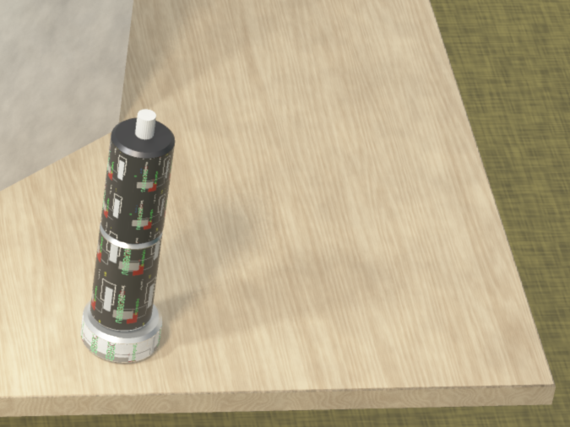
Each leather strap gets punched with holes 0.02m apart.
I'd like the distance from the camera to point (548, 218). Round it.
Around 5.3m.
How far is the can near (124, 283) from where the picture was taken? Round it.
Maybe 3.9m.
